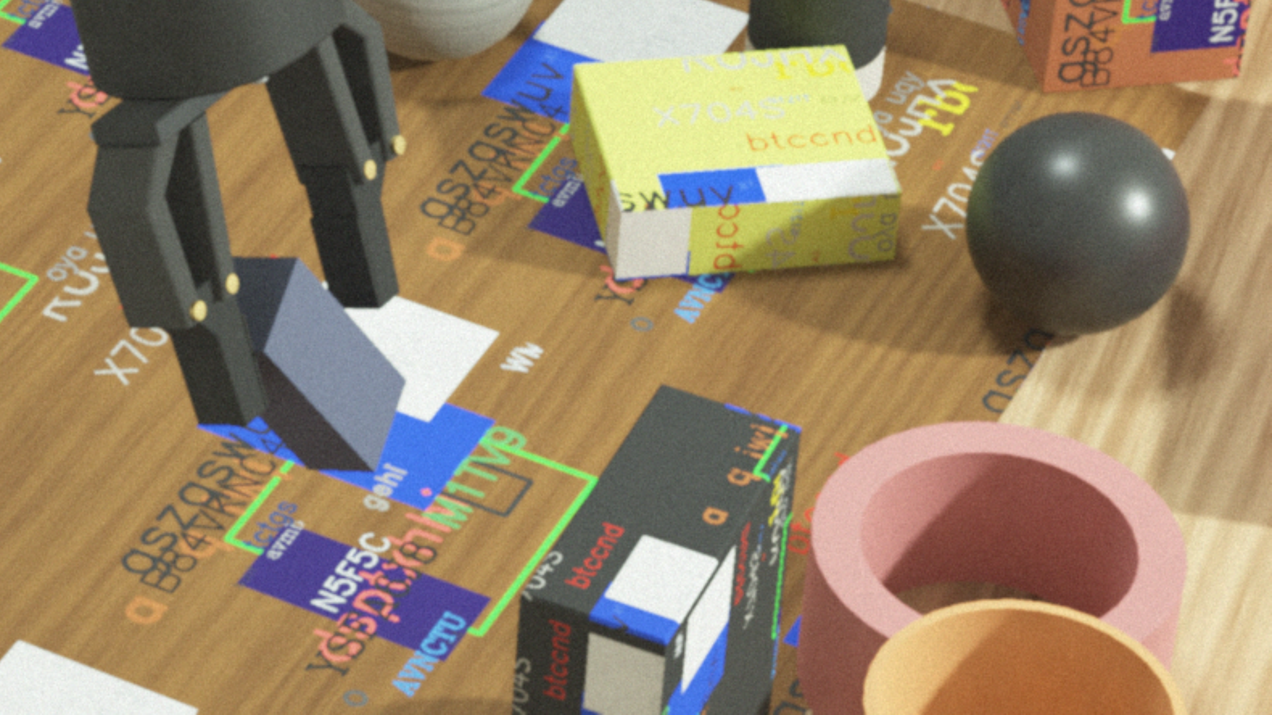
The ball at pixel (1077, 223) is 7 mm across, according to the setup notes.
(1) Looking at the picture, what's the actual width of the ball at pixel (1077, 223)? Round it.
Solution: Roughly 7 cm. The 7 mm figure must have the wrong number or unit.
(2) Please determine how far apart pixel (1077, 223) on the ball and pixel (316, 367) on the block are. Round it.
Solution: ~31 cm
